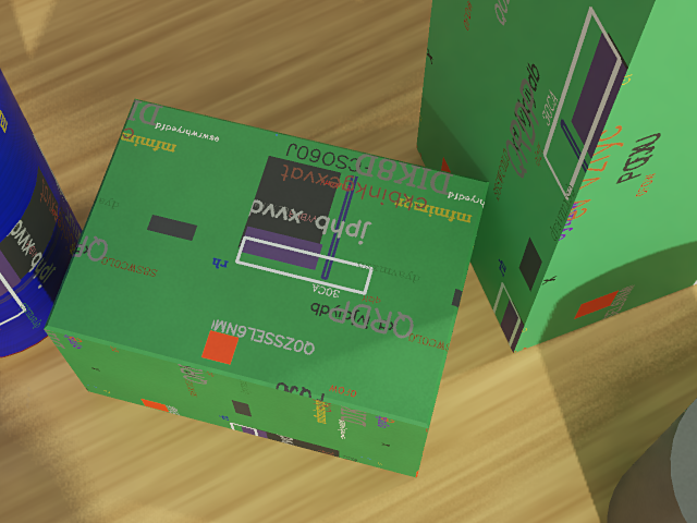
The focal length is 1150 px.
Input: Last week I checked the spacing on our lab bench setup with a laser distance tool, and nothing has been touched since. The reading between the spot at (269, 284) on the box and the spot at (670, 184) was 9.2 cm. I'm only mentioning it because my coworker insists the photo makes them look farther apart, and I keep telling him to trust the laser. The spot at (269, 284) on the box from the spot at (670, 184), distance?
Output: 9.2 cm
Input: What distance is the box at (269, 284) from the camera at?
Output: roughly 26.7 cm
